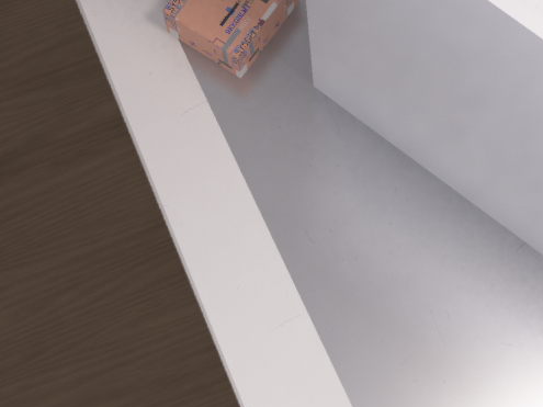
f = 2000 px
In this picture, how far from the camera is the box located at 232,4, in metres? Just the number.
1.231

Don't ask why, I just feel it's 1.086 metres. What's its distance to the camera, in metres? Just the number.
1.231

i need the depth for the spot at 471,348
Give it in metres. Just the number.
1.184

